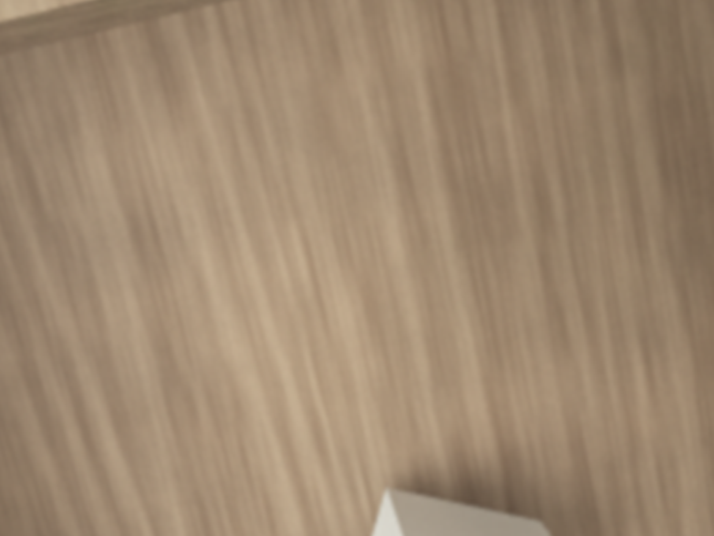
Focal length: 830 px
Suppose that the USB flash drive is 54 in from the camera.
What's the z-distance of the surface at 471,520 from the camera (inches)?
approximately 7.1 in
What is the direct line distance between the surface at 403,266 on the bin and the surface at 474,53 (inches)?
approximately 1.8 in
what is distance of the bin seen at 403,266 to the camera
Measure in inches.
approximately 6.8 in
